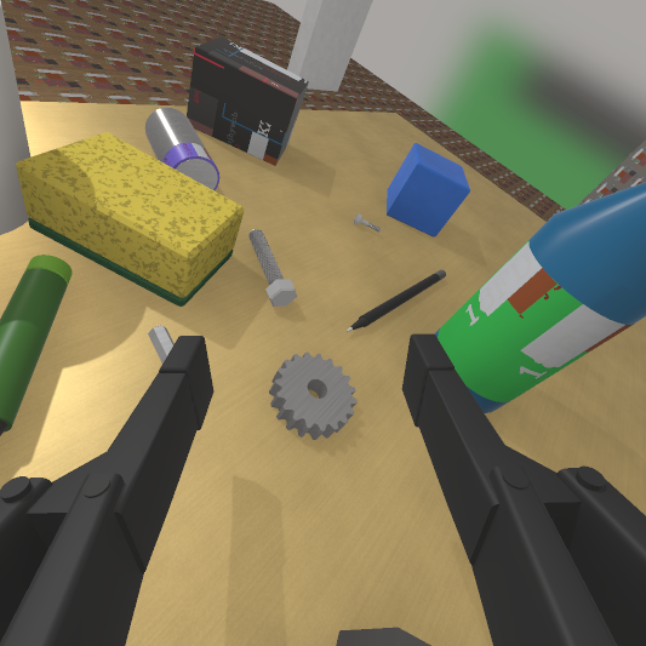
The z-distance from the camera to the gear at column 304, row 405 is 16.5 cm.
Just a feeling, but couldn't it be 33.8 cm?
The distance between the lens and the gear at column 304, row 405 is 16.5 cm.
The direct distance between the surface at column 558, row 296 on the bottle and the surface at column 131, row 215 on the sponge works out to 19.7 cm.
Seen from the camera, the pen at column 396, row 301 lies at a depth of 25 cm.
